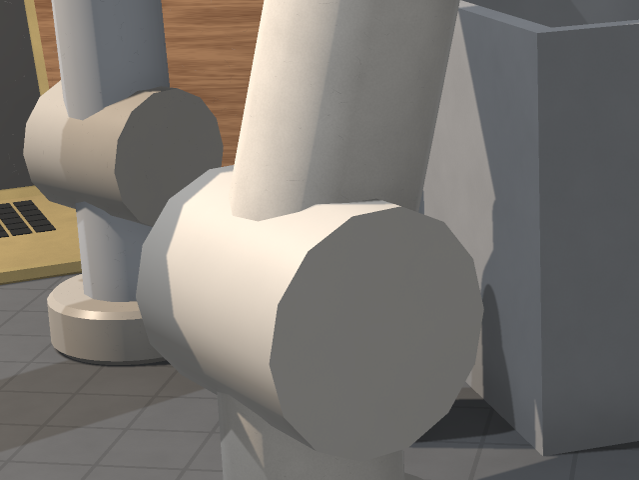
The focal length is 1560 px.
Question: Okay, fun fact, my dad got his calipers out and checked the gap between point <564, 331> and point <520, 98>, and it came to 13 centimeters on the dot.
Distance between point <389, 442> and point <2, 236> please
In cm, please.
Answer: approximately 75.2 centimeters

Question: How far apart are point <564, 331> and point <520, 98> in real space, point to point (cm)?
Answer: 13 centimeters

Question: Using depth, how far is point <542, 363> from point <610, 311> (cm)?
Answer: approximately 4.8 centimeters

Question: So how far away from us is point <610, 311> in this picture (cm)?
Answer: approximately 86.3 centimeters

